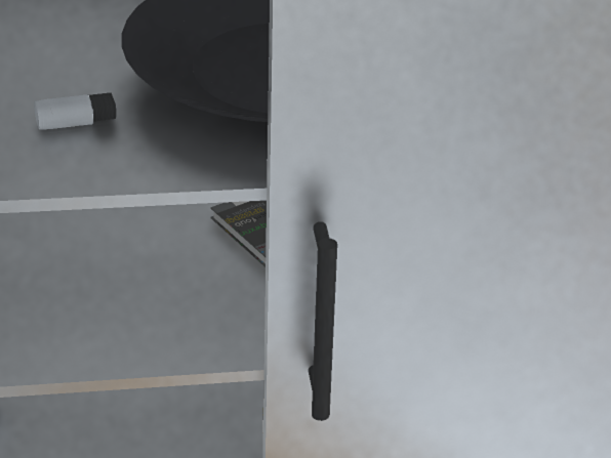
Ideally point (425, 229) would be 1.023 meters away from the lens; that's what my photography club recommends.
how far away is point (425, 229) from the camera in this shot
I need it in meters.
Estimated at 0.965 meters.
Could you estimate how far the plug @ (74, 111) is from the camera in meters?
It's 0.991 meters away.
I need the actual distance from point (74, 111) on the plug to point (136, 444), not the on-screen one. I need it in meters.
Just about 0.283 meters.
